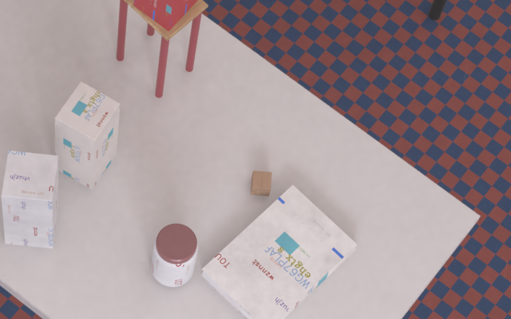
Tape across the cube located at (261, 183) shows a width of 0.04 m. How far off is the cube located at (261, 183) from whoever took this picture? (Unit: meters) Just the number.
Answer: 3.5
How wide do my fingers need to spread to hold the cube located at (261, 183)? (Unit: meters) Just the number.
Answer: 0.04
